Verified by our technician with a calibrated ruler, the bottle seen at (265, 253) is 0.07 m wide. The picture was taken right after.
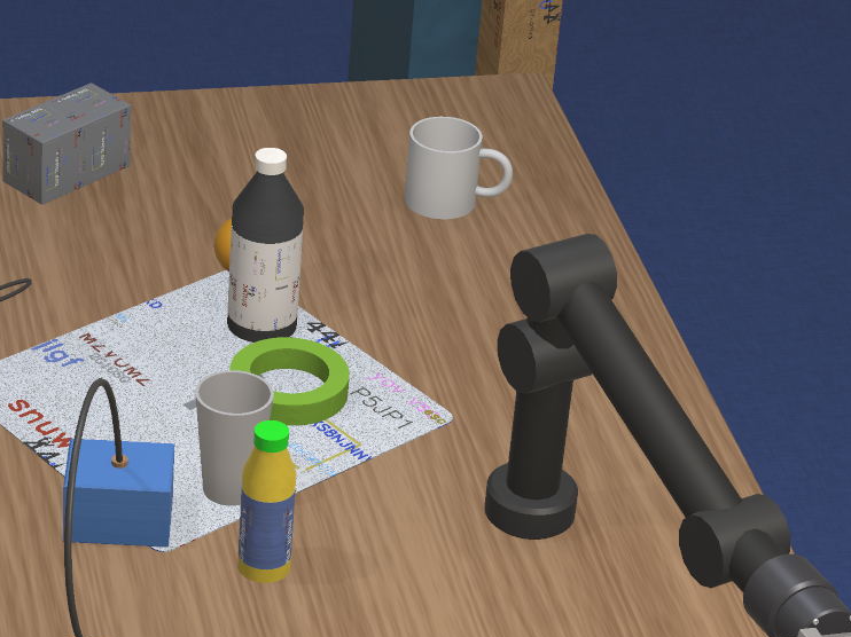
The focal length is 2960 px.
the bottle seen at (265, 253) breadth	0.07 m
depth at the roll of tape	2.93 m
